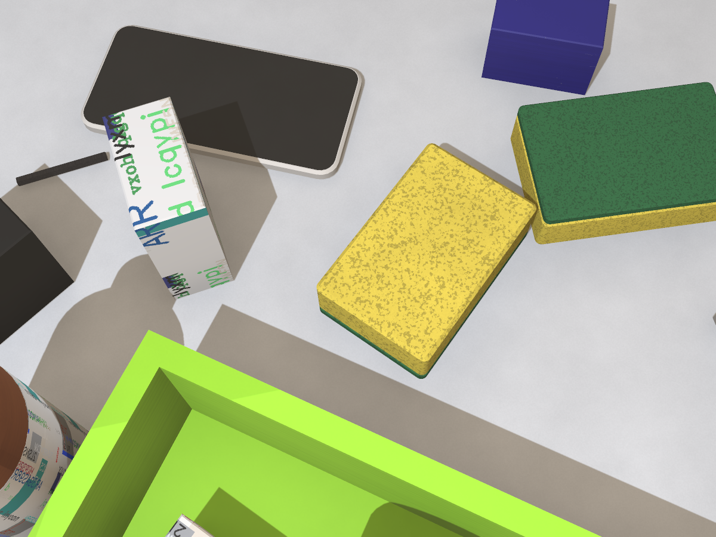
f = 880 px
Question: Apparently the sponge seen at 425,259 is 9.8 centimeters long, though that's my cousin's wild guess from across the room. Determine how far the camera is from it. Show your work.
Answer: Actual span ≈ 10.3 cm
Endpoints: (364, 341), (483, 173)
Span in pixels = √((483 - 364)² + (341 - 173)²) = 206 px
Distance = focal length · actual span / span in pixels = 880 · 10.3 / 206 = 44.0 cm
